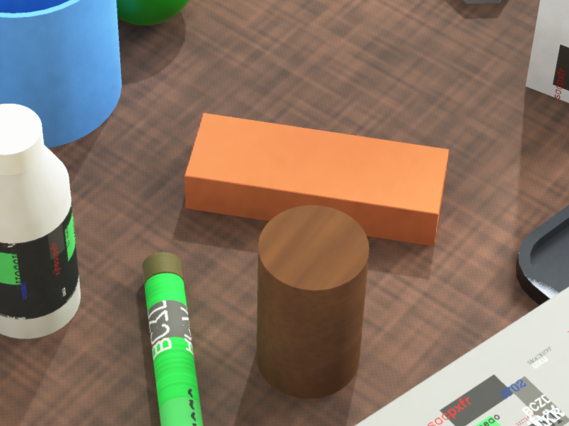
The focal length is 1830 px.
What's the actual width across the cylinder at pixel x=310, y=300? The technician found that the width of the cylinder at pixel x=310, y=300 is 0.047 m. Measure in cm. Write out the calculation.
True span ≈ 4.7 cm (as stated)
No estimate is needed, so the answer is 4.7 cm.
